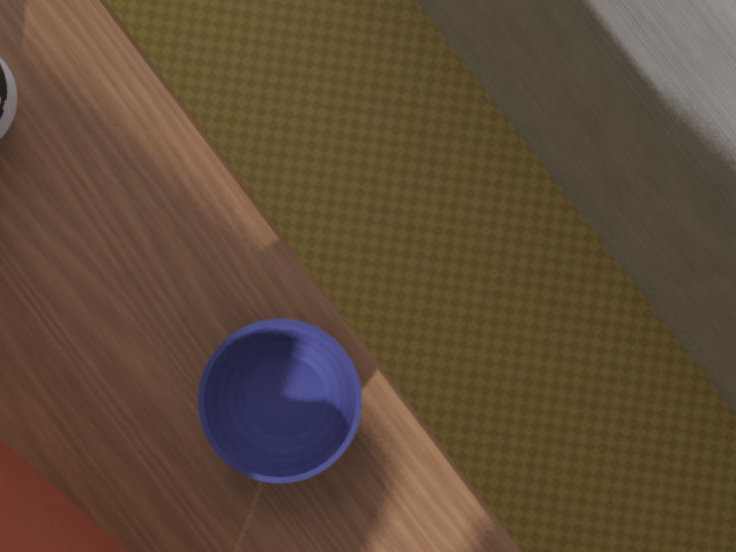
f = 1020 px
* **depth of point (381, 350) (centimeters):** 126
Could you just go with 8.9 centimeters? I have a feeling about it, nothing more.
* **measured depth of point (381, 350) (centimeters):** 126
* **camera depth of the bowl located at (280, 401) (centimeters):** 54.5
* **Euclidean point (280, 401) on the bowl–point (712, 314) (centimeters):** 64.9
